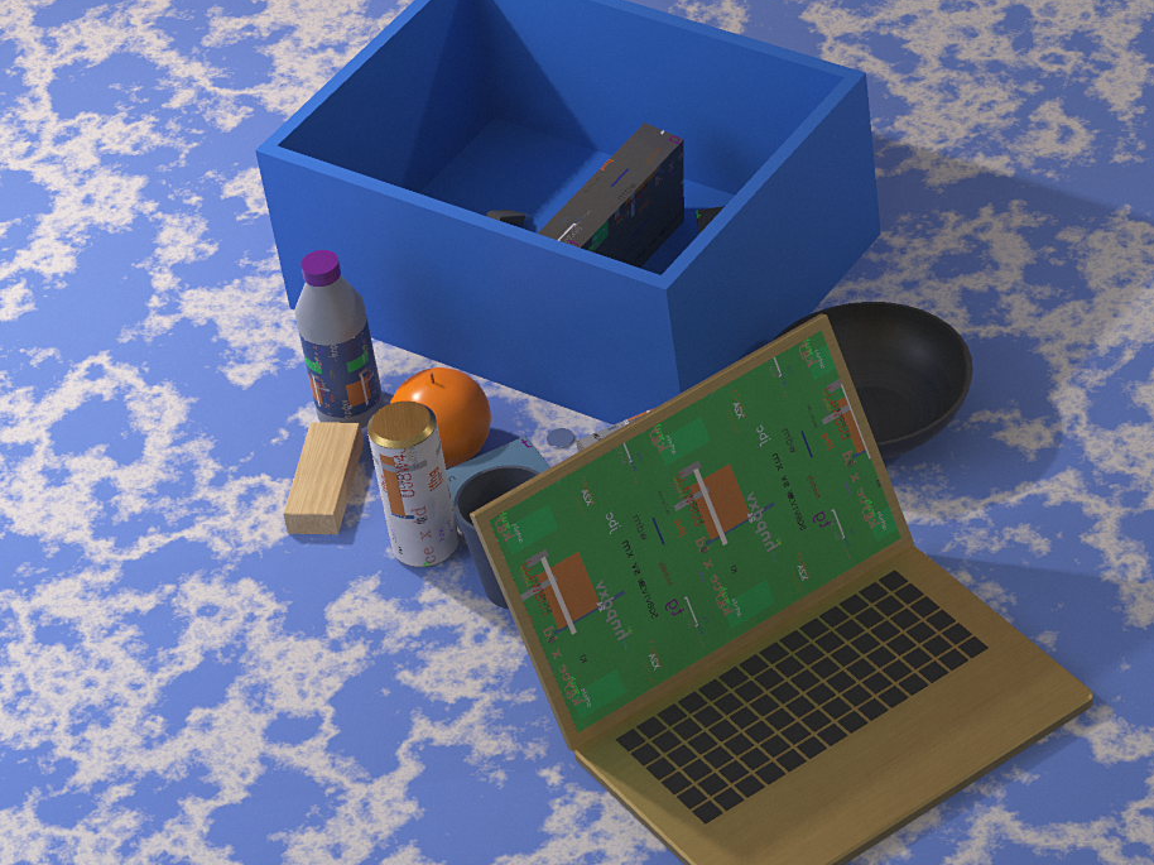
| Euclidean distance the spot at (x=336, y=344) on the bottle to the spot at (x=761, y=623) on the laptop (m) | 0.43 |
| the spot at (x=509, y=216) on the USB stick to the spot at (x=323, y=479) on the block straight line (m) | 0.34 |
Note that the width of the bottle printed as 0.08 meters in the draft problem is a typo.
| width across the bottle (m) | 0.05 |
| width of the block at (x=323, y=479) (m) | 0.05 |
